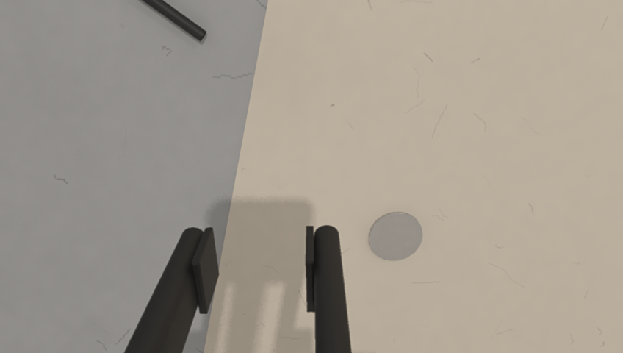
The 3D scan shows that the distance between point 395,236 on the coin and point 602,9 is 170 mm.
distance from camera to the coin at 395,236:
275 mm
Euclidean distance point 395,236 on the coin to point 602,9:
170 mm
